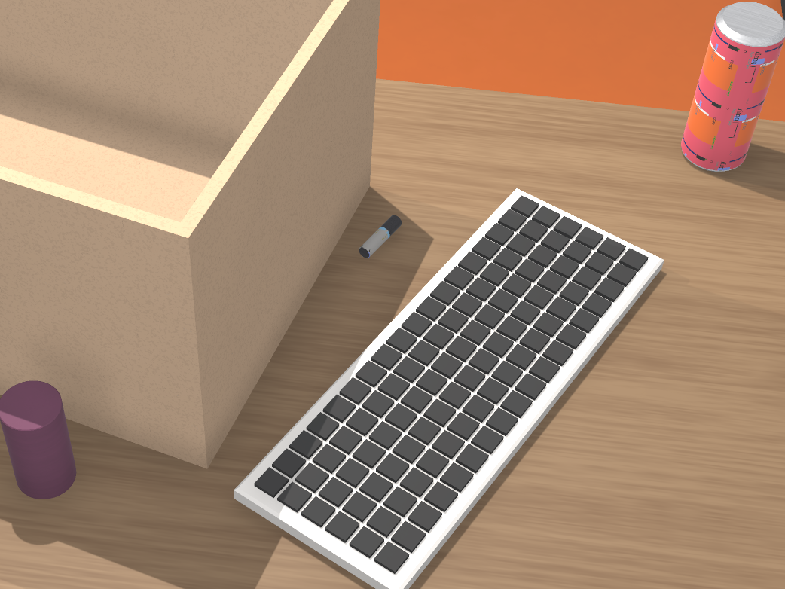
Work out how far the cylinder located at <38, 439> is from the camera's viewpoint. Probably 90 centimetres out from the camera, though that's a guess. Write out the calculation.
True size ≈ 3.8 cm
Edges: (8, 447), (68, 432)
Apparent size = √((68 - 8)² + (447 - 432)²) = 62 px
Focal length ≈ 1380 px
Distance from the camera = focal length · true size / apparent size = 1380 · 3.8 / 62 = 84.6 cm
